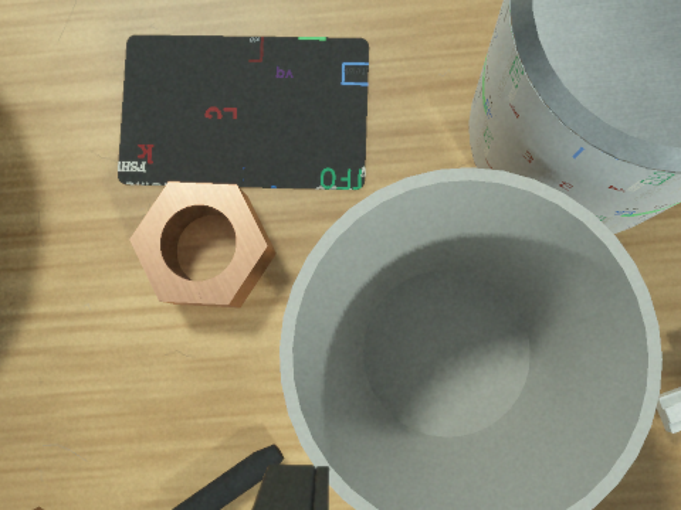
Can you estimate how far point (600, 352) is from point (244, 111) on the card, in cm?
About 14.7 centimeters, straight-line.
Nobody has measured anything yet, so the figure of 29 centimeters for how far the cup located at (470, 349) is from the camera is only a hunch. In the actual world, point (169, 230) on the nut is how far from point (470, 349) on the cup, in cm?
I get 10.6 centimeters.
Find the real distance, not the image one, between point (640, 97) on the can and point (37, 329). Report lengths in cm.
Around 21 centimeters, point to point.
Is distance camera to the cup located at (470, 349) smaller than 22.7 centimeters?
No
